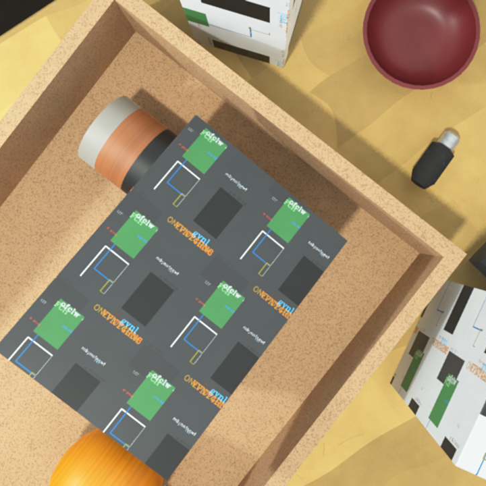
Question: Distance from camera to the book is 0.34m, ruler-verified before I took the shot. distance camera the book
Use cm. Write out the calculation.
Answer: Depth = 34.0 cm (your figure)
No estimate is needed, so the answer is 34.0 cm.
